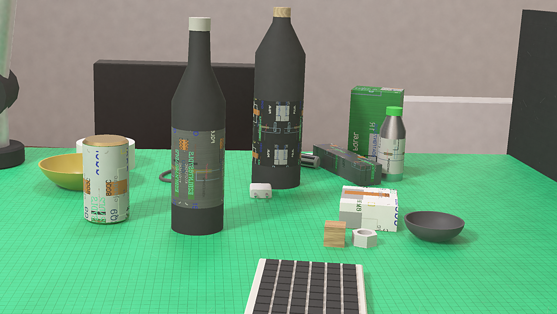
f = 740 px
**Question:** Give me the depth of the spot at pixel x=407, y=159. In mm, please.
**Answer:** 1549

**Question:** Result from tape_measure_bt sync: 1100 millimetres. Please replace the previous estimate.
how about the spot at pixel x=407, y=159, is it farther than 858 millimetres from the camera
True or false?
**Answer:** True

